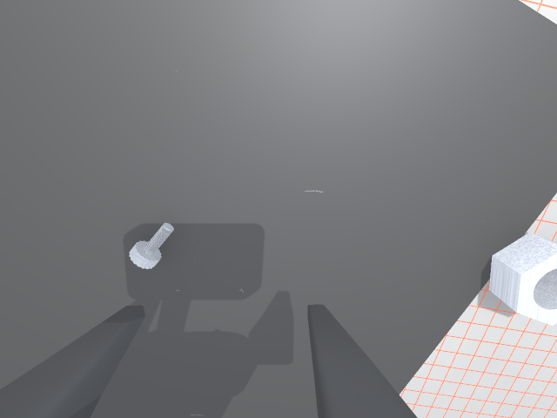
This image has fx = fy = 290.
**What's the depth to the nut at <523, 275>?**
0.143 meters

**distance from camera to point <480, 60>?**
0.132 meters

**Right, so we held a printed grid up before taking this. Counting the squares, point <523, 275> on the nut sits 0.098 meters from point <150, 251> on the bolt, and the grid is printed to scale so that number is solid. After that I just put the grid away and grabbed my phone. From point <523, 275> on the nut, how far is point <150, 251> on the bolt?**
0.098 meters

